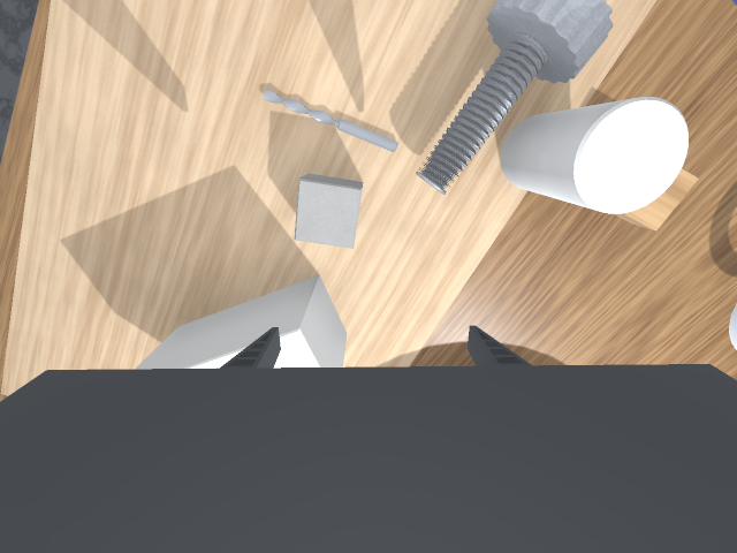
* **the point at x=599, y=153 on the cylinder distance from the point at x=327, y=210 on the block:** 4.5 inches
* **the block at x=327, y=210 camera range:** 6.6 inches
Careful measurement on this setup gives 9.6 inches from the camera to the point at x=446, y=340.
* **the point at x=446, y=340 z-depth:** 9.6 inches
